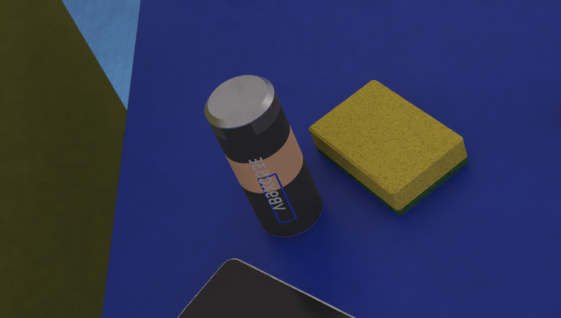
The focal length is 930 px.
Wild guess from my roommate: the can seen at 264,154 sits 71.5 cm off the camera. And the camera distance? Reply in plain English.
Around 66.7 cm.

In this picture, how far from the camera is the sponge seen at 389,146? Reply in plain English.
Looks like 72.9 cm.

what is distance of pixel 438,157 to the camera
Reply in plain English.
Estimated at 70.6 cm.

